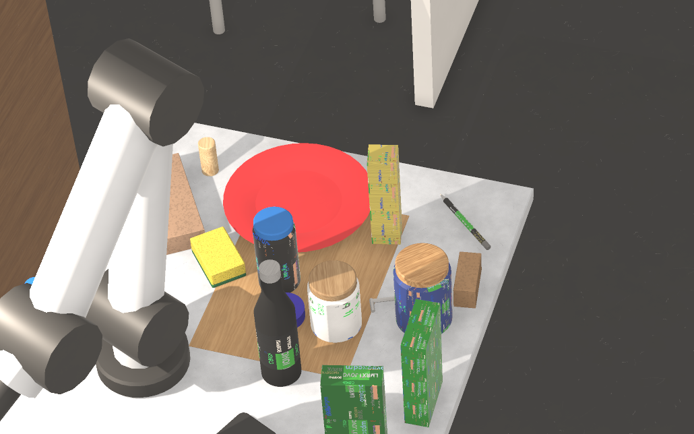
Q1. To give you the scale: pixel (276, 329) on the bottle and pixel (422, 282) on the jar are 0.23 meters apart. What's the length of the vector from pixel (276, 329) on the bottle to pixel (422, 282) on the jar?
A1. The direct distance between pixel (276, 329) on the bottle and pixel (422, 282) on the jar works out to 0.23 meters.

